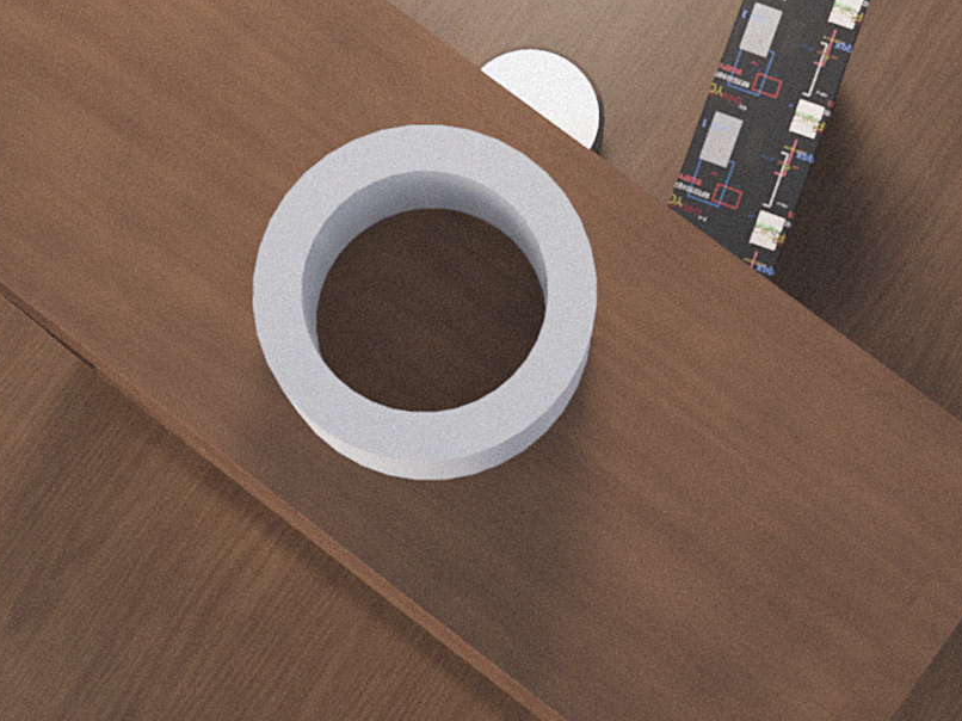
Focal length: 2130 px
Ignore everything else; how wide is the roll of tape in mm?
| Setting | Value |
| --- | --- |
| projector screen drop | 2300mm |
105
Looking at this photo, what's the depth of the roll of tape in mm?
677
